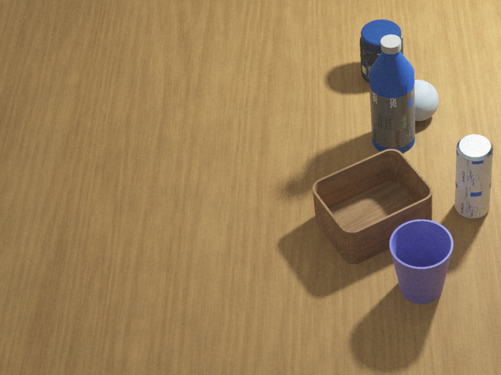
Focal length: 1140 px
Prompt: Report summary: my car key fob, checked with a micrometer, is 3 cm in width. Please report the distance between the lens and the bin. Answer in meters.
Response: 1.74m

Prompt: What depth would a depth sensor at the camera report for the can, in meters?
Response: 1.64m

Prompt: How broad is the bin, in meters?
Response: 0.17m

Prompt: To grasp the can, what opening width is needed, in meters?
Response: 0.05m

